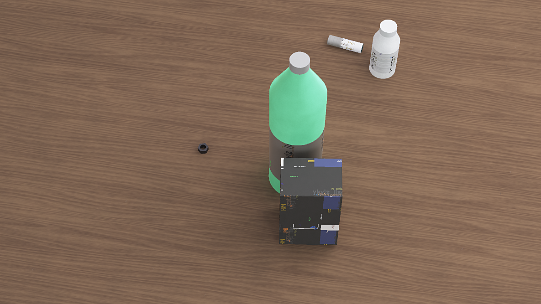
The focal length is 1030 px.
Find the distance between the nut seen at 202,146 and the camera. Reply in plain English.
Close to 1.78 m.
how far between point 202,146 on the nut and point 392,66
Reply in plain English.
The distance is about 0.37 m.
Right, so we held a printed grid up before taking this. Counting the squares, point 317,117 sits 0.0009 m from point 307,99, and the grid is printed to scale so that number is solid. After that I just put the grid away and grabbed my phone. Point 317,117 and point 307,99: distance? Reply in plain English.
Roughly 0.04 m. The 0.0009 m figure must have the wrong number or unit.
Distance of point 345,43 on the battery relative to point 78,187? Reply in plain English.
About 0.55 m, straight-line.
